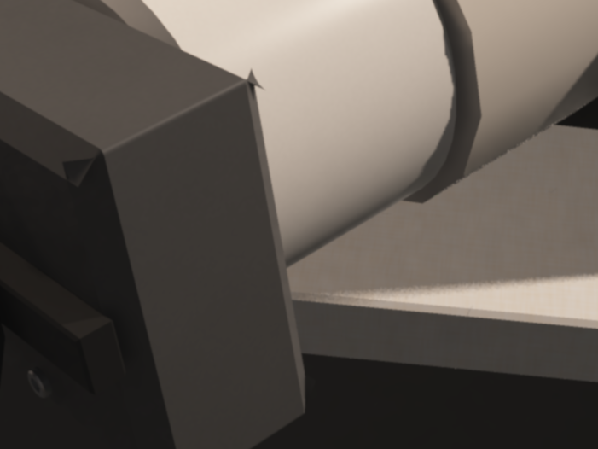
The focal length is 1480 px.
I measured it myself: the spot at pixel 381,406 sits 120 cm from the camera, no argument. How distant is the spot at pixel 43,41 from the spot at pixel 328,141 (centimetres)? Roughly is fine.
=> 4 cm.
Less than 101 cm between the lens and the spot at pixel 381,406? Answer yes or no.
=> No.
